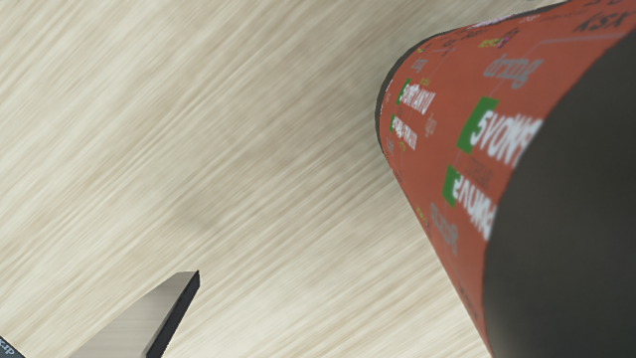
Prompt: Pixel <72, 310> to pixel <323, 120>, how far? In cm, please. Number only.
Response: 13

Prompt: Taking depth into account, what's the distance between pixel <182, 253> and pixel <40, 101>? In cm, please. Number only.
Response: 7.3

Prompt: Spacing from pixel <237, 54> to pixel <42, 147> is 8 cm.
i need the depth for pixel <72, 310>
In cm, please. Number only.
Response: 16.3

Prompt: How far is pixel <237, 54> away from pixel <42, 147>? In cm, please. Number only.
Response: 8

